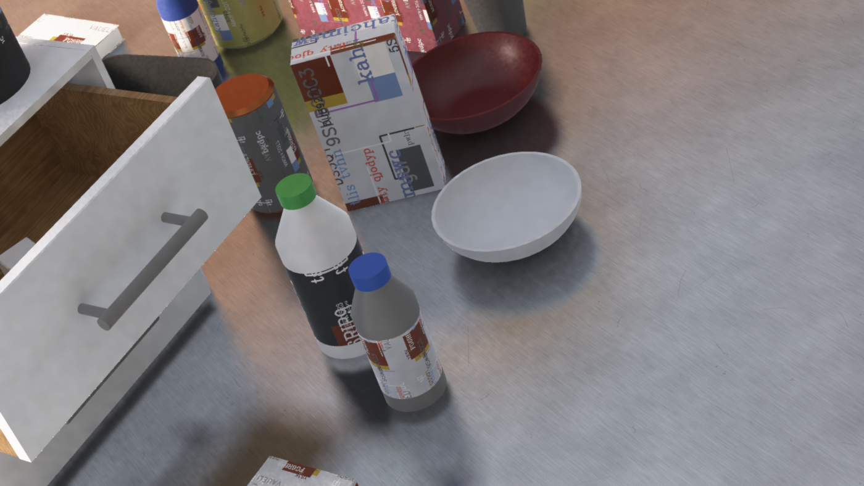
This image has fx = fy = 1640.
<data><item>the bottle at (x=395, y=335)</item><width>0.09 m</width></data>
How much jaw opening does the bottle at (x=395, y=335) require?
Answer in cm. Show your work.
Physical size ≈ 9.0 cm (your figure)
There's nothing to calculate: the width is 9.0 cm.
